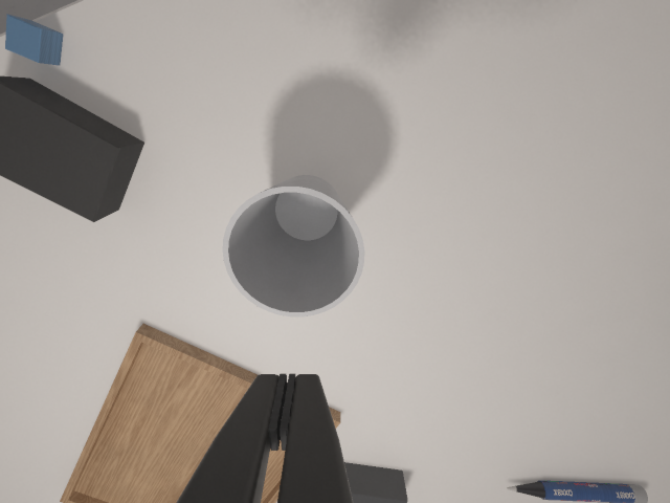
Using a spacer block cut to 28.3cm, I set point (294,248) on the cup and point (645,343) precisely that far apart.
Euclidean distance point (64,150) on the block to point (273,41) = 13.1cm.
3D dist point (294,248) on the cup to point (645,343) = 28.3cm.
